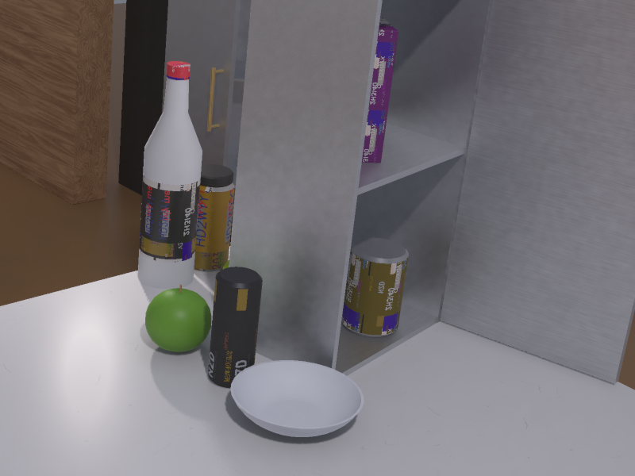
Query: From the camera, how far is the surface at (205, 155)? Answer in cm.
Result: Close to 301.3 centimeters.
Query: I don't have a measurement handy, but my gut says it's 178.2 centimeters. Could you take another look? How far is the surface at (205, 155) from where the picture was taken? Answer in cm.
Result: I'd estimate 301.3 centimeters.
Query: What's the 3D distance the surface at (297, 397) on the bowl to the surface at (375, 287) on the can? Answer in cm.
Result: Around 19.6 centimeters, point to point.
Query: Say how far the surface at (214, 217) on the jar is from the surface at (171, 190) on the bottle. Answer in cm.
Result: Looks like 10.4 centimeters.
